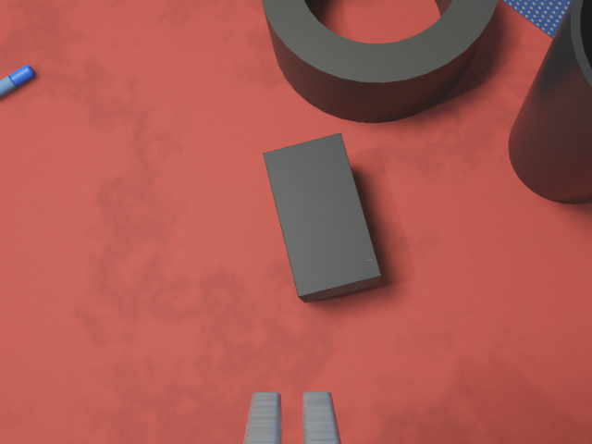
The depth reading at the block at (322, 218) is 239 mm.
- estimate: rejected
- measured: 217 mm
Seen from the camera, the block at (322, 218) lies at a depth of 217 mm.
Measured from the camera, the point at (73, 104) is 281 mm away.
